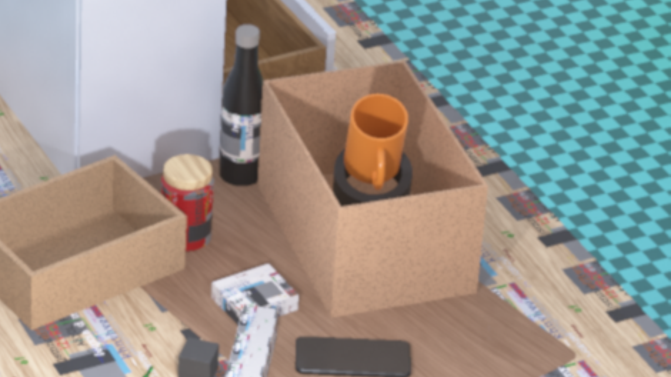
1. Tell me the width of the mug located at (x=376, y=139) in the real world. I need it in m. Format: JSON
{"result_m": 0.07}
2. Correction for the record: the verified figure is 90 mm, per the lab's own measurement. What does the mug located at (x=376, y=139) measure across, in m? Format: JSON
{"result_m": 0.09}
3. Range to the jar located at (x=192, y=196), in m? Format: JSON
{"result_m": 4.77}
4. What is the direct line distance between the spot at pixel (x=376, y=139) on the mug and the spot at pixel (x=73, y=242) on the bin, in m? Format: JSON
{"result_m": 0.54}
